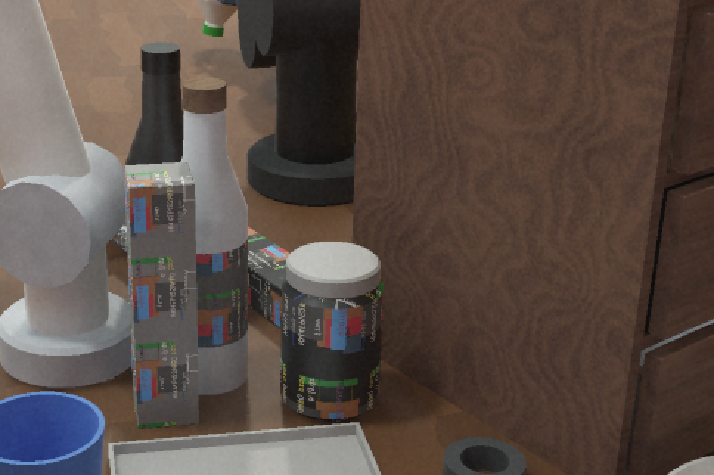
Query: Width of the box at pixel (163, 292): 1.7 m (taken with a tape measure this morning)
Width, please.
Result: That 1.7 m doesn't fit this picture. I'd estimate 1.7 in.
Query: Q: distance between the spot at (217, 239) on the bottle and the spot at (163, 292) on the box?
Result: It's about 2.4 in.
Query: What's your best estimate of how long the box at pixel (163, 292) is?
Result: It's about 7.4 in long.
